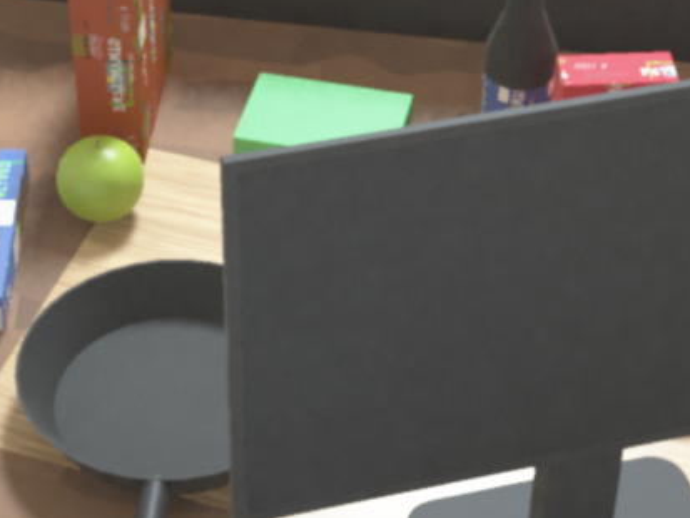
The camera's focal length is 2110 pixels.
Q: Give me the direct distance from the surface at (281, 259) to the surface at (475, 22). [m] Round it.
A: 0.8
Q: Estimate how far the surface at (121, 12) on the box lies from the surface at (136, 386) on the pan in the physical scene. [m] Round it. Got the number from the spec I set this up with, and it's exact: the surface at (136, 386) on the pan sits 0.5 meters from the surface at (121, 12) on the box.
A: 0.5
